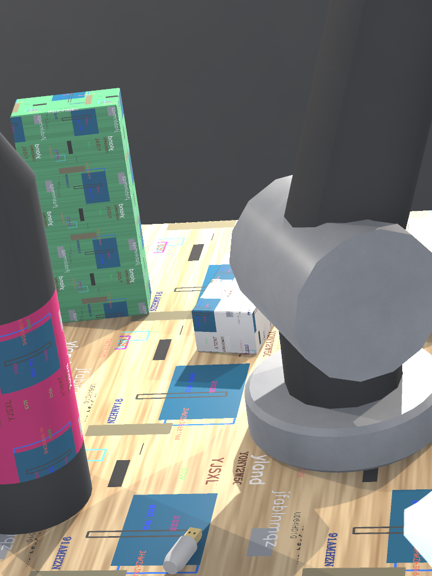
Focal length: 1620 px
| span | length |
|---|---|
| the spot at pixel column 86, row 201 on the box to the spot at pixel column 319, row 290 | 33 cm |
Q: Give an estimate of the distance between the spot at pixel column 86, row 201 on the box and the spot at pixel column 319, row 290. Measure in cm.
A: 33 cm
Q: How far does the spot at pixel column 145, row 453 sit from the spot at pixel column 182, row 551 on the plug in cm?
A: 14.8 cm
